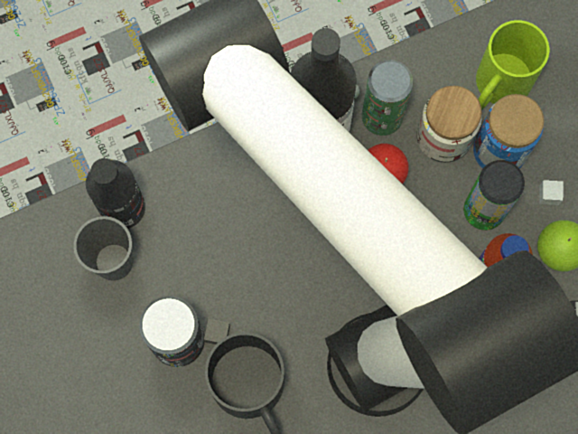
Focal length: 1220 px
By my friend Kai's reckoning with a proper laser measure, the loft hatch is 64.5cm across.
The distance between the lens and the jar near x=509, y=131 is 142.5cm.
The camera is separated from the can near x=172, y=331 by 137.1cm.
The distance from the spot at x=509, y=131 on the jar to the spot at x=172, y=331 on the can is 45.3cm.
